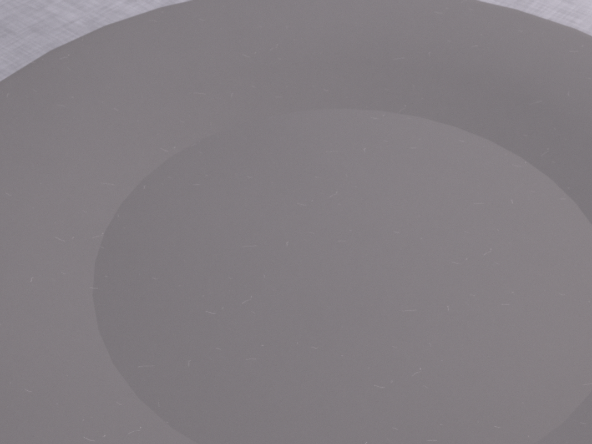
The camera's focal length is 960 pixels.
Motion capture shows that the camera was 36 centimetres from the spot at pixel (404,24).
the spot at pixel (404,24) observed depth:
36 centimetres
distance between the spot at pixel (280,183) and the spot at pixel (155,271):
5.4 centimetres
